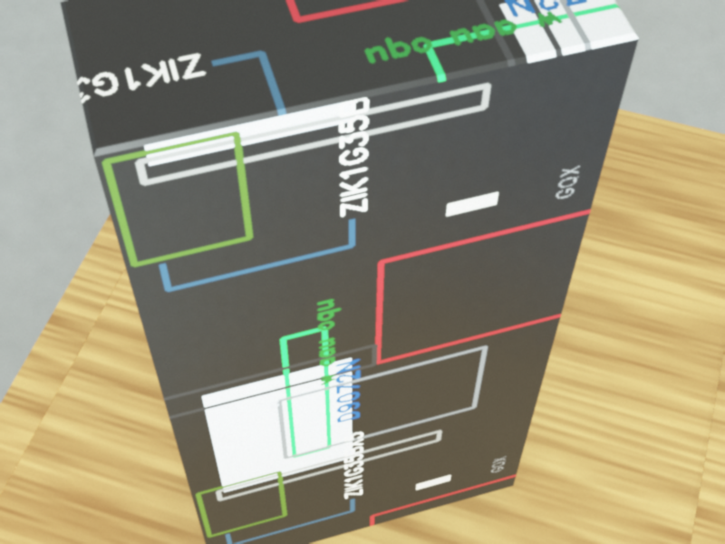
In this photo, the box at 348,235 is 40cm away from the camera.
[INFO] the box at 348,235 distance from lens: 40cm.
